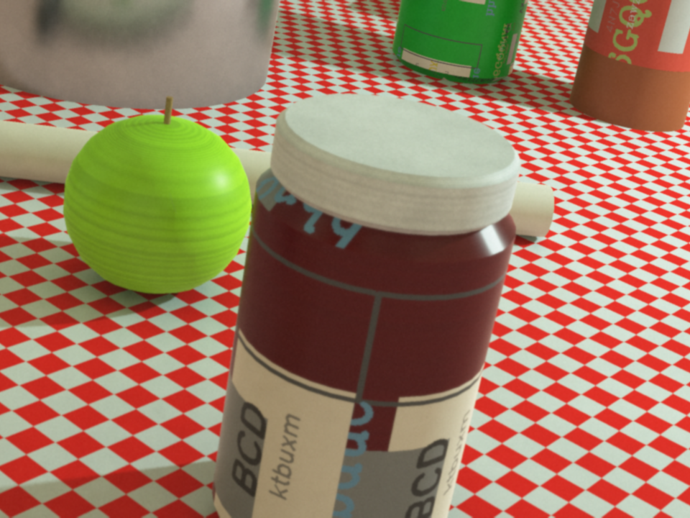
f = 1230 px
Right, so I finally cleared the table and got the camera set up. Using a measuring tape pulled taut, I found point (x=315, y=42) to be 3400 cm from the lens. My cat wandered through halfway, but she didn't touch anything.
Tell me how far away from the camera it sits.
3400 cm can't be right. It looks like about 85 cm.
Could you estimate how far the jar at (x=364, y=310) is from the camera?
roughly 30 cm
